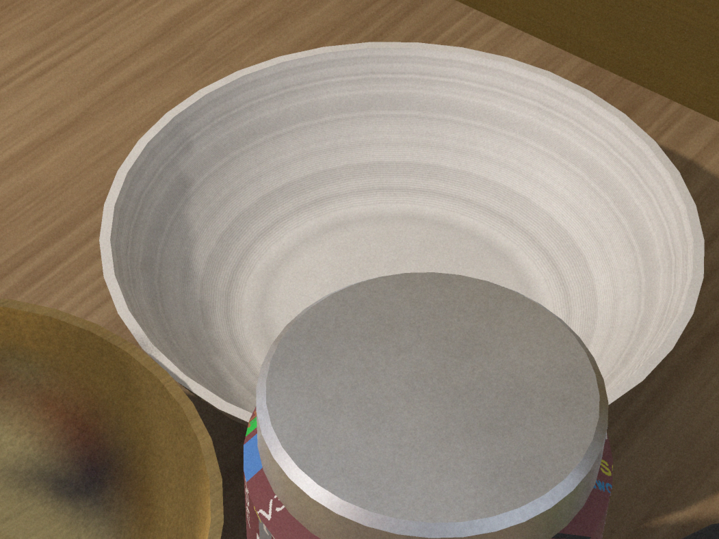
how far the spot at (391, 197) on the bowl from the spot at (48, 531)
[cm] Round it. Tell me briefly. Estimated: 16 cm.
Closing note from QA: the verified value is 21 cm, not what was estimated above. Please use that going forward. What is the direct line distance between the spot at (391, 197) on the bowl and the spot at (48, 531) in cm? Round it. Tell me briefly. From what you told me, 21 cm.
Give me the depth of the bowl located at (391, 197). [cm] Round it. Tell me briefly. That's 70 cm.
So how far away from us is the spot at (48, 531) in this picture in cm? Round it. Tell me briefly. It's 58 cm away.
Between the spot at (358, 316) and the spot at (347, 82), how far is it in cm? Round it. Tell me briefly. I get 26 cm.
